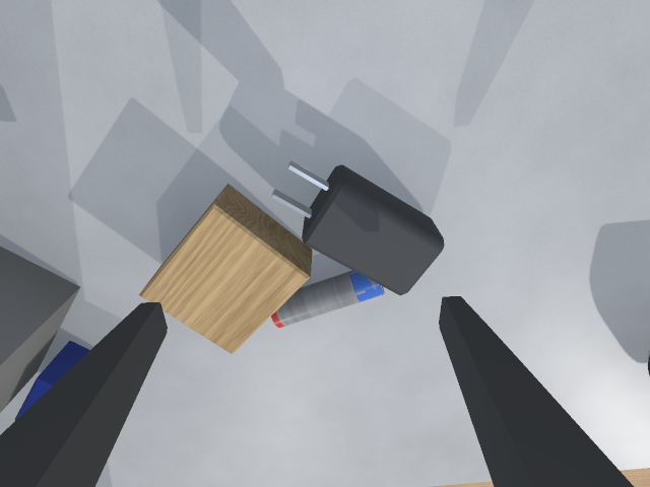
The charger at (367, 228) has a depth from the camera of 143 millimeters.
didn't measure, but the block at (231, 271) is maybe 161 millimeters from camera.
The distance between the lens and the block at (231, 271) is 153 millimeters.
